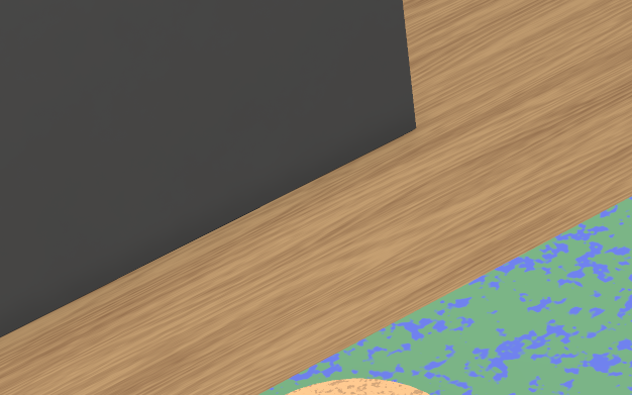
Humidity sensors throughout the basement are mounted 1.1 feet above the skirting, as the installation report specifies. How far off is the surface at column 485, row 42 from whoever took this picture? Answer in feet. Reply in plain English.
In camera coordinates, the surface at column 485, row 42 has a depth of 10.8 feet.

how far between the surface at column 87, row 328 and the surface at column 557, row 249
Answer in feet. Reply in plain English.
As the crow flies, the surface at column 87, row 328 to the surface at column 557, row 249 is 4.8 feet.

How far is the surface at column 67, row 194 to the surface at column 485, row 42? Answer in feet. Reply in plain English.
The direct distance between the surface at column 67, row 194 and the surface at column 485, row 42 works out to 1.7 feet.

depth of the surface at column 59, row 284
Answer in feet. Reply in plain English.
The camera is separated from the surface at column 59, row 284 by 9.8 feet.

